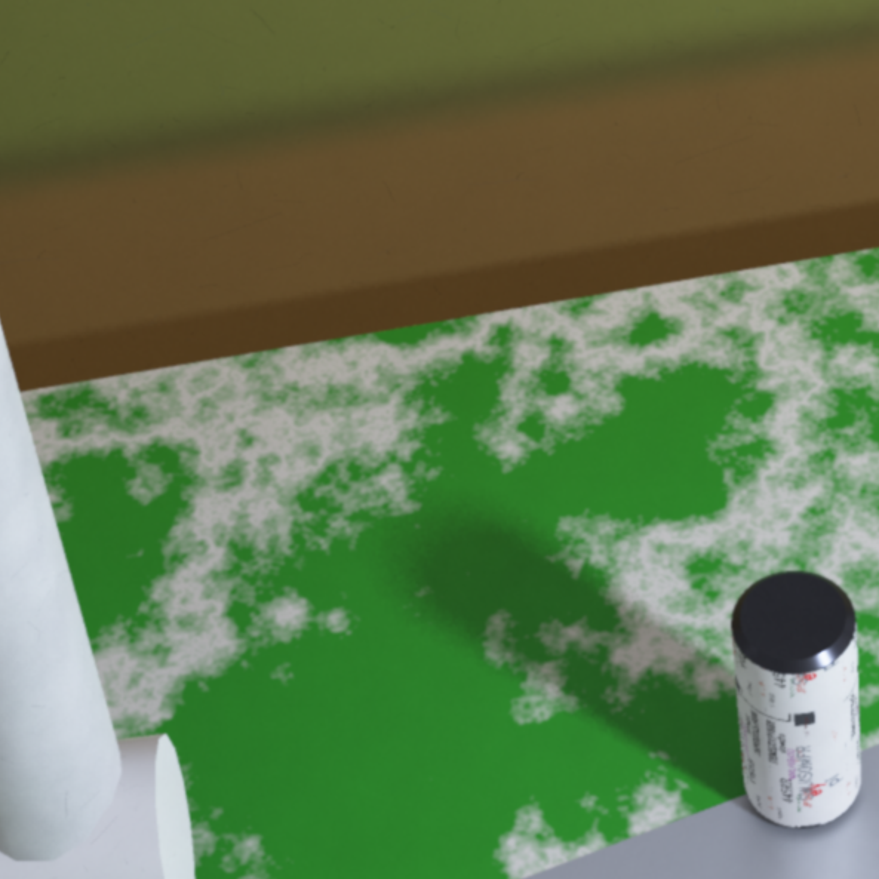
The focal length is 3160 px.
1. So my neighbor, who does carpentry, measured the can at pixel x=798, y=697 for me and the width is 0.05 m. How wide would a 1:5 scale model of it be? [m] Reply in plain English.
That comes to 0.01 m.
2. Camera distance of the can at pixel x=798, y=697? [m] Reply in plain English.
The camera is 1.3 m from the can at pixel x=798, y=697.
